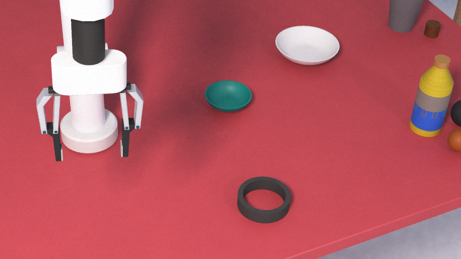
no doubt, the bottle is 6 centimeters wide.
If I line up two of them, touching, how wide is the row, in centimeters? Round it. 12 centimeters.
